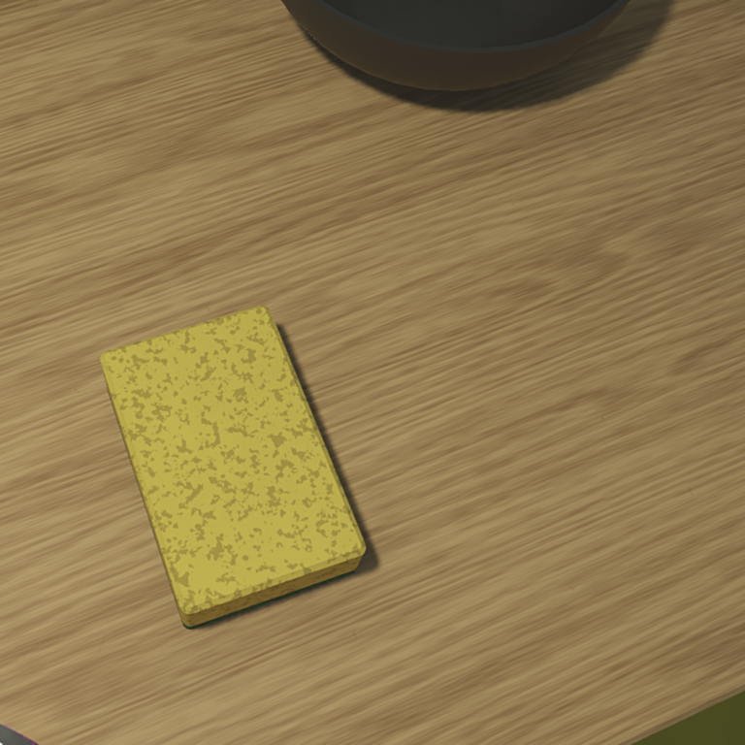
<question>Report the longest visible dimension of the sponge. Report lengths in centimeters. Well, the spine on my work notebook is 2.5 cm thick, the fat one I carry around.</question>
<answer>11.1</answer>
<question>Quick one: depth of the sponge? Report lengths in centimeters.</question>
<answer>38.1</answer>
